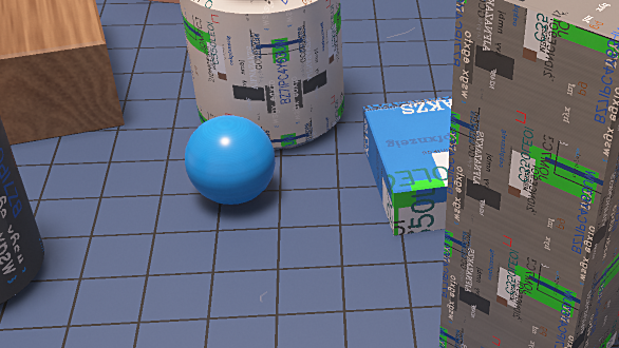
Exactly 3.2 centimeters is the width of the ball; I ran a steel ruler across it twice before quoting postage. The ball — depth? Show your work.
Real size = 3.2 cm (your figure)
Opposite edges: (198, 128), (261, 191)
Size in the image = √((261 - 198)² + (191 - 128)²) = 89 px
Focal length ≈ 930 px
Depth = focal length · real size / size in the image = 930 · 3.2 / 89 = 33.4 cm
